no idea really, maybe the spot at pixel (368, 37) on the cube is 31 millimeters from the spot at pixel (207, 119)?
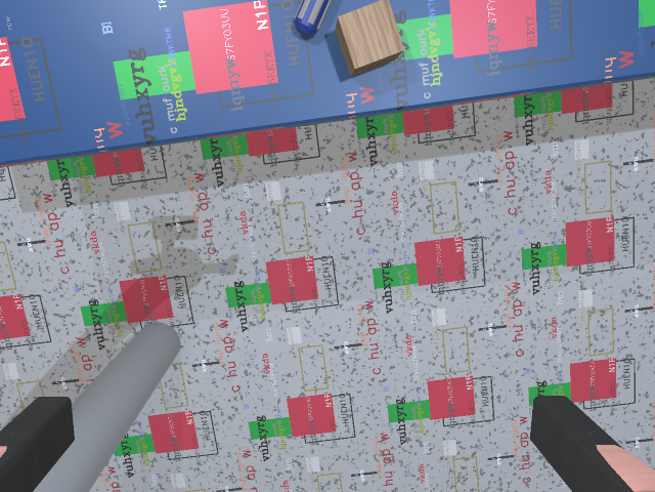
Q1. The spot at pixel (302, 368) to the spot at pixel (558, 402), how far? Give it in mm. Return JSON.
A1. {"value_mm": 933}

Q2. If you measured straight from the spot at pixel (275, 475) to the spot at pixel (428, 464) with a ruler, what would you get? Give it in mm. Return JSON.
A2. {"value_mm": 333}

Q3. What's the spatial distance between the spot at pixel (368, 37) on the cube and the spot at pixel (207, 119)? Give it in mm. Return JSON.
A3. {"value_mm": 107}

